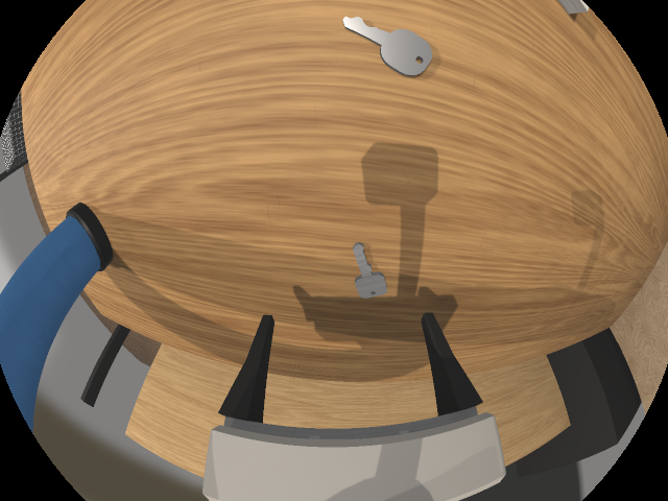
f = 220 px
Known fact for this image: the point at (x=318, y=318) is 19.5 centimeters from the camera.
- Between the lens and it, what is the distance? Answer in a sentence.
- The depth is 19.5 centimeters.
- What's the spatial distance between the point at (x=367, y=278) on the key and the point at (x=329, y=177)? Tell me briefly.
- 7.7 centimeters
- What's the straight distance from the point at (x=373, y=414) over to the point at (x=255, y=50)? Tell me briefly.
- 67.6 centimeters
